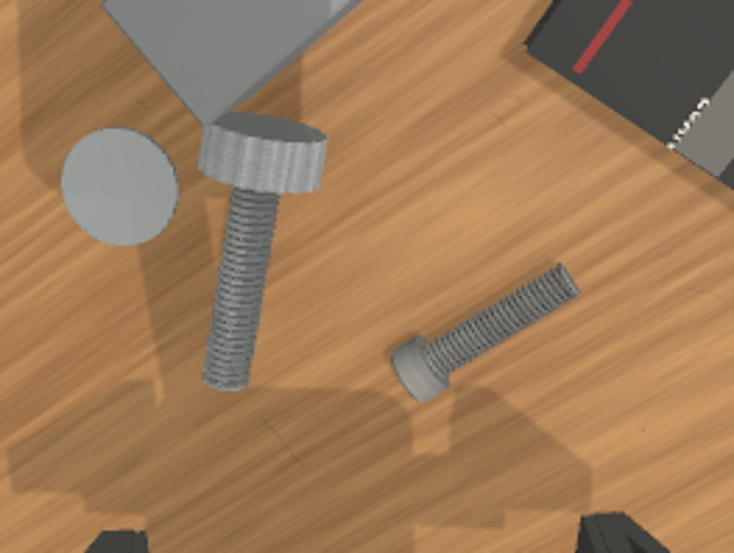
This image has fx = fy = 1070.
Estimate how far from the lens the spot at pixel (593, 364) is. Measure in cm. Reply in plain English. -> Looks like 22 cm.
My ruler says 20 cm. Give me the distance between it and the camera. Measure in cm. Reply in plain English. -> From what you told me, 20 cm.
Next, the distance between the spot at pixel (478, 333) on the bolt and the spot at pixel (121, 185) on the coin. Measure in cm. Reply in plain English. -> 7 cm
